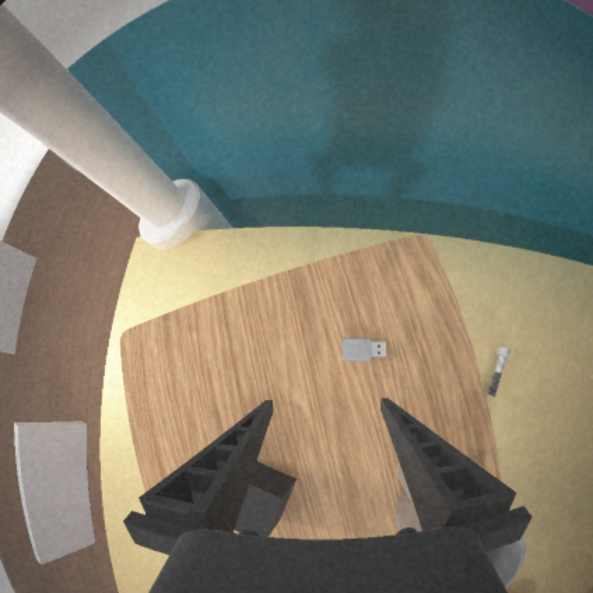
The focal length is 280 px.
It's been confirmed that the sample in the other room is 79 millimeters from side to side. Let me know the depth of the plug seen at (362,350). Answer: 208 millimeters.
